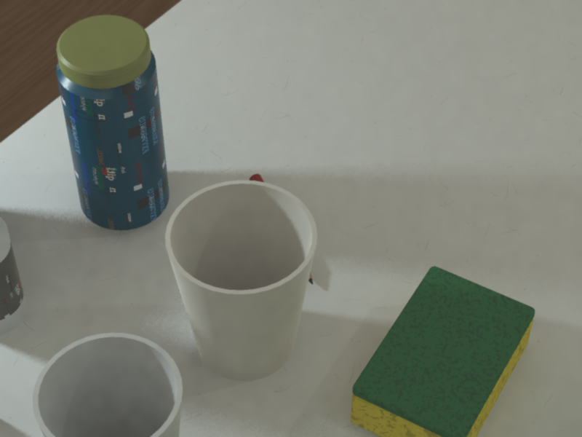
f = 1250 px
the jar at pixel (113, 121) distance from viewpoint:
80.7 centimetres.
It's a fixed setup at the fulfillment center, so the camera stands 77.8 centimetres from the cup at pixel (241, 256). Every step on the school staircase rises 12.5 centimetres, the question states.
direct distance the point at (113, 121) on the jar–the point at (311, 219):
14.3 centimetres.
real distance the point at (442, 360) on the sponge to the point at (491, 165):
20.7 centimetres.
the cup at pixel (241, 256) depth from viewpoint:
77.8 centimetres.
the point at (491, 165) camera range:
89.3 centimetres.
